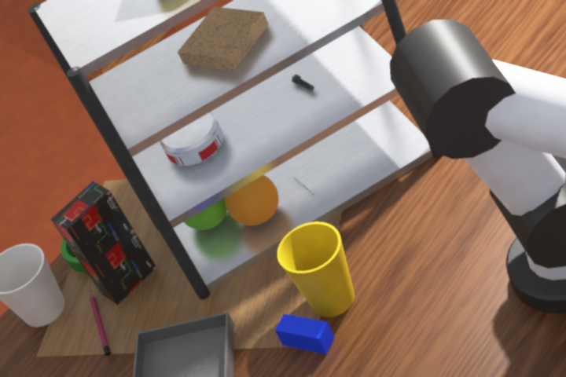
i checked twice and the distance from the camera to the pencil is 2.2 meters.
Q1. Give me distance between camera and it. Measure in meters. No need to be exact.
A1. 2.2

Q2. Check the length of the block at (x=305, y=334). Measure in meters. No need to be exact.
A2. 0.1

